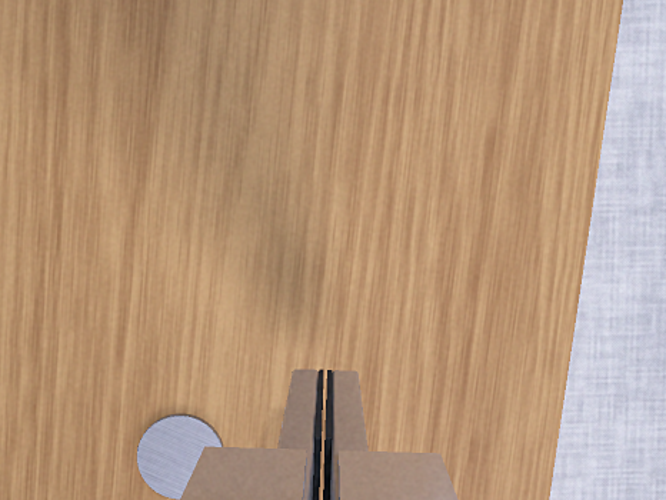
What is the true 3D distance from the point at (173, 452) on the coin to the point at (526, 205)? Approx. 119 millimeters
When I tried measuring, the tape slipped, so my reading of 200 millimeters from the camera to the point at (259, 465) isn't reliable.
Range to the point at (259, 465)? Approx. 89 millimeters
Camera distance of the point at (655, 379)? Approx. 167 millimeters
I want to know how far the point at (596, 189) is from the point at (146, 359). Approx. 133 millimeters
